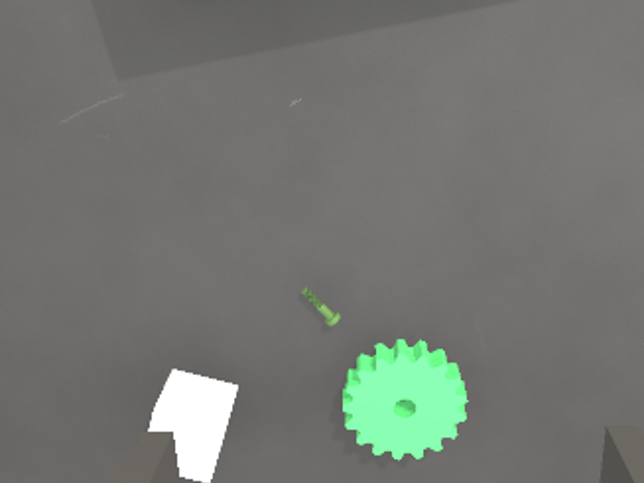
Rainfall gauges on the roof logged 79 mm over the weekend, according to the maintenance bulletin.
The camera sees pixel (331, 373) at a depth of 268 mm.
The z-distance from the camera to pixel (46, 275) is 258 mm.
